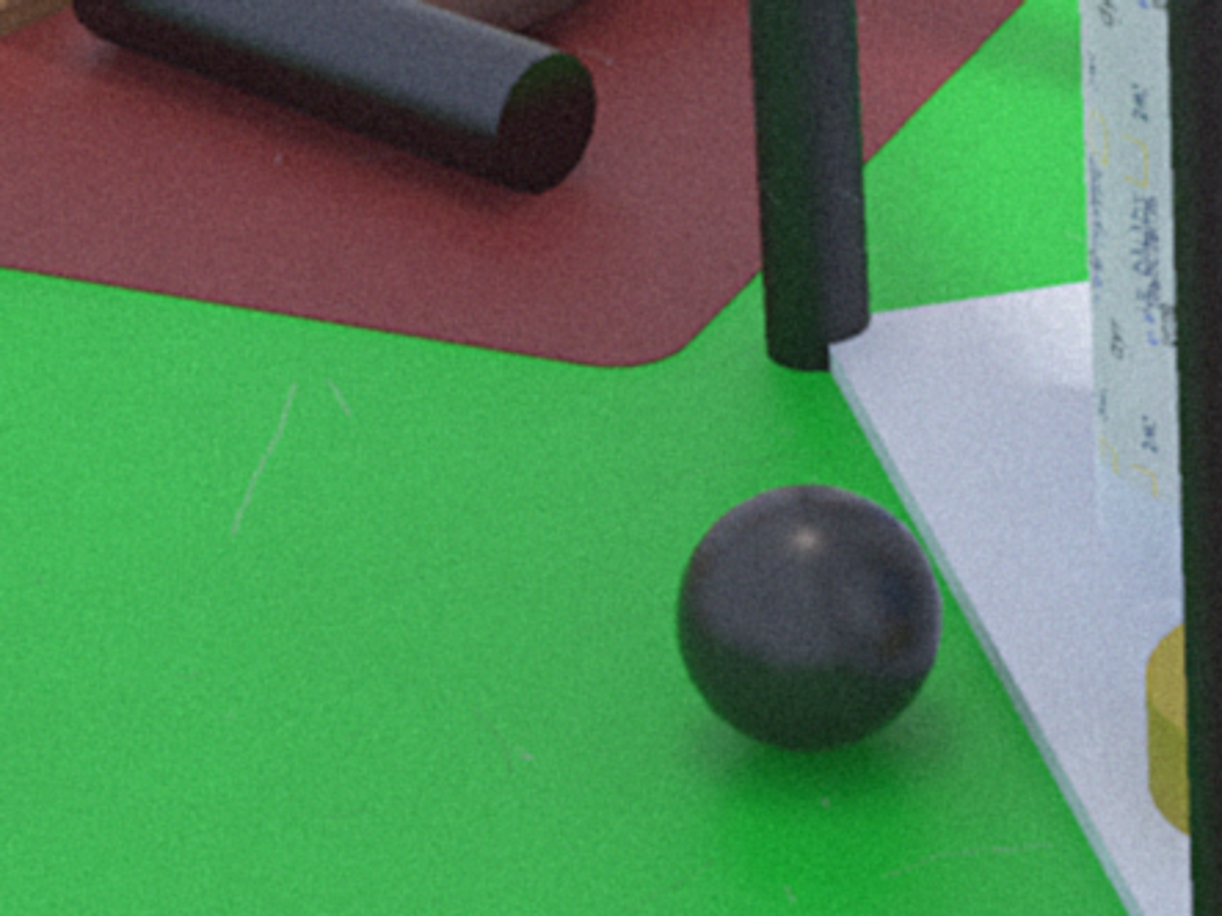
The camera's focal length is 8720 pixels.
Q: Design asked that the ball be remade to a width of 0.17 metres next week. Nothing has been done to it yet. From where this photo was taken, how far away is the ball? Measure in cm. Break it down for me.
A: Real size ≈ 4.2 cm
Edge pixels: (713, 524), (901, 712)
Size in pixels = √((901 - 713)² + (712 - 524)²) = 266 px
Depth = focal length × real size / size in pixels = 8720 × 4.2 / 266 = 137.7 cm
